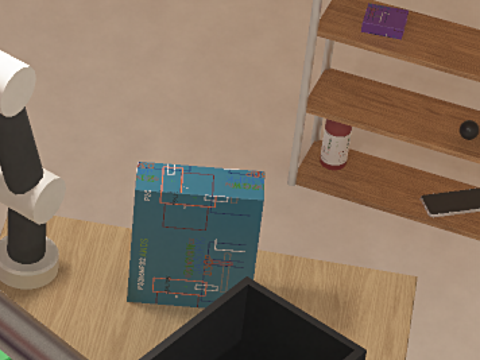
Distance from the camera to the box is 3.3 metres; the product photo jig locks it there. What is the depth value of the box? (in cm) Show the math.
Depth ≈ 330.0 cm, as given
No estimate is needed, so the answer is 330.0 cm.
